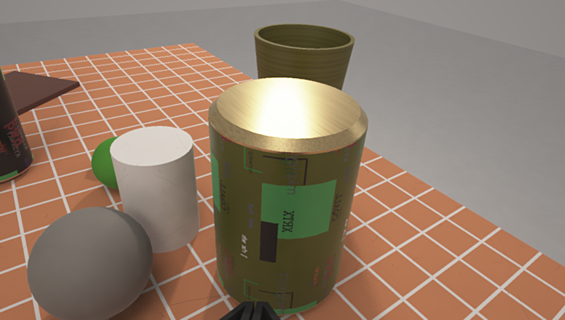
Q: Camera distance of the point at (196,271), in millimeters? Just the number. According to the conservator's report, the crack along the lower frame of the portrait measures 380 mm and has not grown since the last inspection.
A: 223
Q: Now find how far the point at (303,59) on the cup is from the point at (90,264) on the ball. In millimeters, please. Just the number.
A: 179
